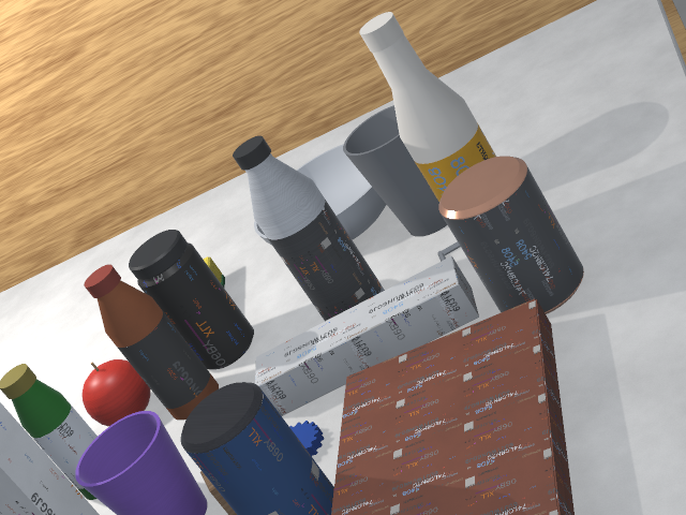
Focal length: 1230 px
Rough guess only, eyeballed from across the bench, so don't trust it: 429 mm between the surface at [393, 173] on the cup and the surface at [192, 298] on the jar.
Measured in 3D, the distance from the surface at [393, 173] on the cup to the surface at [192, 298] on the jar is 215 mm.
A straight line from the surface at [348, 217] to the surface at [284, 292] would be 106 mm long.
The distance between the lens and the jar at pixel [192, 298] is 1112 mm.
